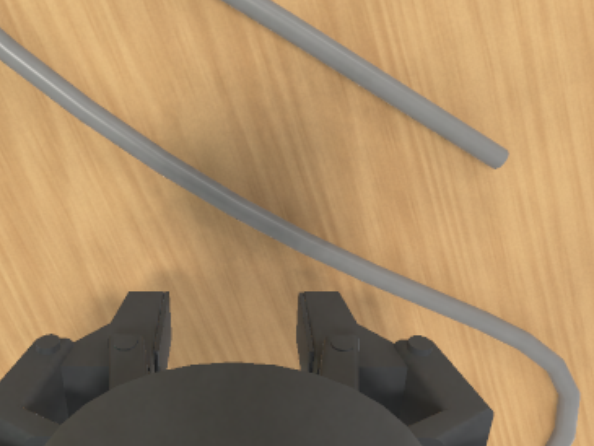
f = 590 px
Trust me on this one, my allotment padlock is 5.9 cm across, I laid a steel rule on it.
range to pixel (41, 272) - 16.8 cm
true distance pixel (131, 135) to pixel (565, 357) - 15.6 cm
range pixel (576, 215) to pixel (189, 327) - 12.2 cm
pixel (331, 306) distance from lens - 13.3 cm
